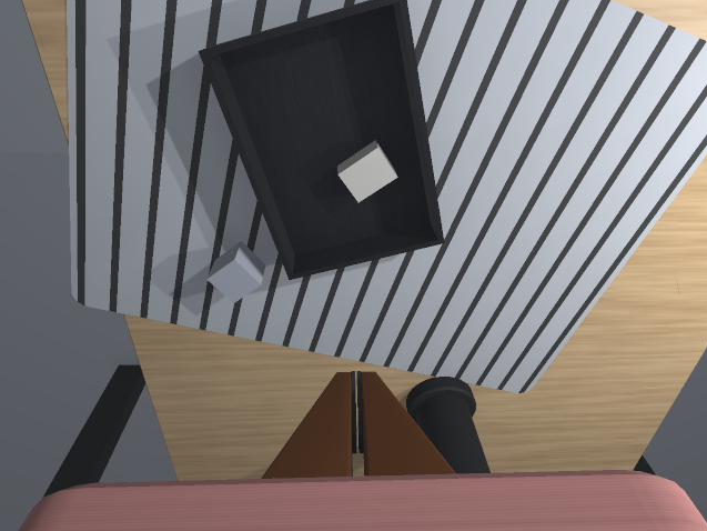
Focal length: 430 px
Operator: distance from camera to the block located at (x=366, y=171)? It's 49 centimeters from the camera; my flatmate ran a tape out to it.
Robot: 49 centimeters
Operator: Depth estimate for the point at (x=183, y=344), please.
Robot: 65.6 centimeters
